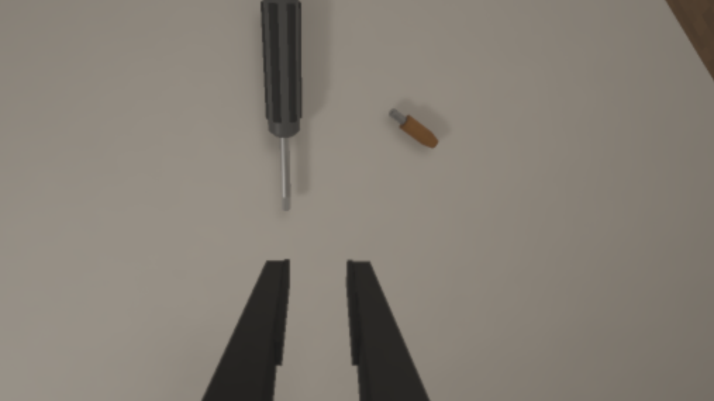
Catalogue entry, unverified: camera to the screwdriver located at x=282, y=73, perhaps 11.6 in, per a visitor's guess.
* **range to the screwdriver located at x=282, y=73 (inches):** 9.5
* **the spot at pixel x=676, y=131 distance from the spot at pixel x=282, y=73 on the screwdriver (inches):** 9.9
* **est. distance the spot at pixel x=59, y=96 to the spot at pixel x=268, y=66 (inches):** 4.8
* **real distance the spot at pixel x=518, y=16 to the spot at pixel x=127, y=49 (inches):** 8.5
